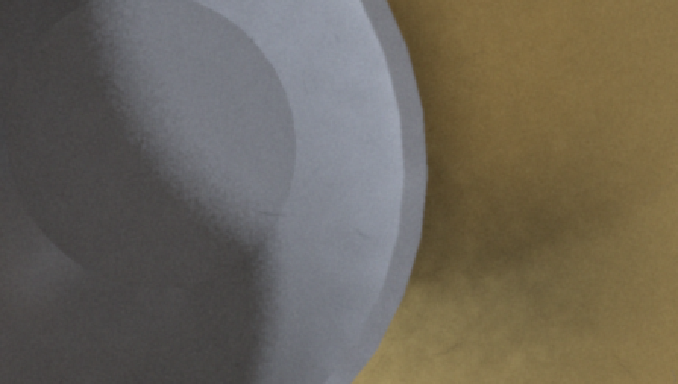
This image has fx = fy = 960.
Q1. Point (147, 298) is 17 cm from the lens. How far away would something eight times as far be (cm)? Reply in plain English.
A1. That comes to 136 cm.

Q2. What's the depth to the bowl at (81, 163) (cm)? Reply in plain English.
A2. Depth: 16.9 cm.

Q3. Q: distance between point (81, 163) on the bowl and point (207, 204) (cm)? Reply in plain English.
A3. 2.3 cm

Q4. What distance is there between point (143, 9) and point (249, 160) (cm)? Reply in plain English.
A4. Straight line: 3 cm.

